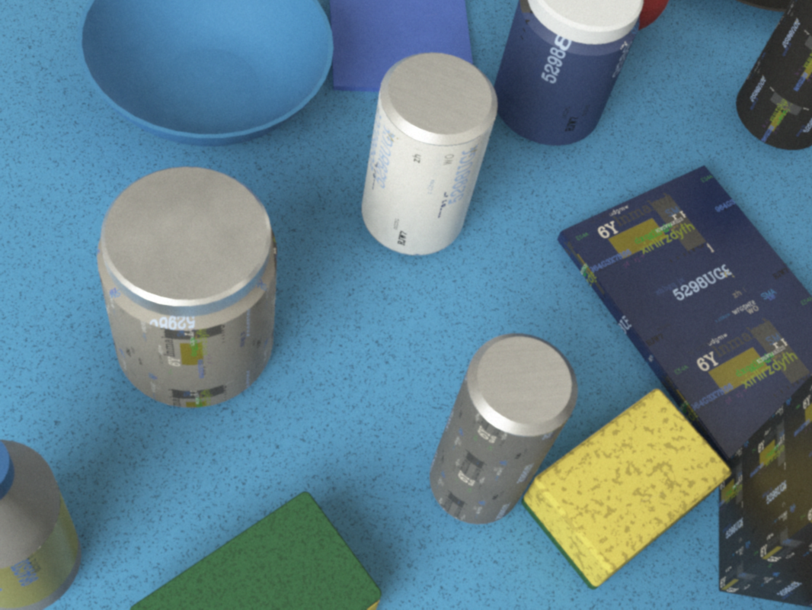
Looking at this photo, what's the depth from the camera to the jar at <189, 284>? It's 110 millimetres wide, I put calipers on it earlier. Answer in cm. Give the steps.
Real size ≈ 11.0 cm (given)
Edge pixels: (106, 304), (276, 268)
Size in the image = sqrt((276 - 106)^2 + (304 - 268)^2) = 174 px
Focal length ≈ 1120 px
Distance = focal length * real size / size in the image = 1120 * 11.0 / 174 = 70.8 cm
